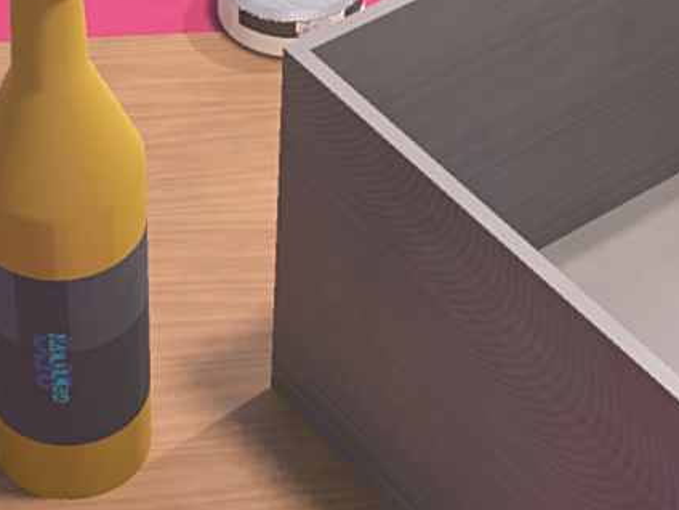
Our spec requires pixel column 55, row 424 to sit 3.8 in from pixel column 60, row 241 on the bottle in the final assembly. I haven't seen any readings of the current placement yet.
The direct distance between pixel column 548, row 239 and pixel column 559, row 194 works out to 1.2 in.
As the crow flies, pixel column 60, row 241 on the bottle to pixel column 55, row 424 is 4.7 in.
